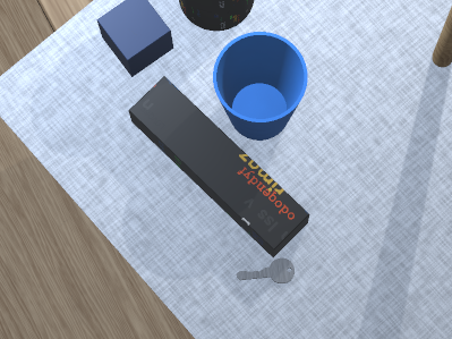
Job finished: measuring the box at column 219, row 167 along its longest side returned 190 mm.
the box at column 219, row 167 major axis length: 190 mm.
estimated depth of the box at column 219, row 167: 1223 mm.
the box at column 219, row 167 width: 50 mm.
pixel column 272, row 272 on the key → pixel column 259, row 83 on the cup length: 183 mm.
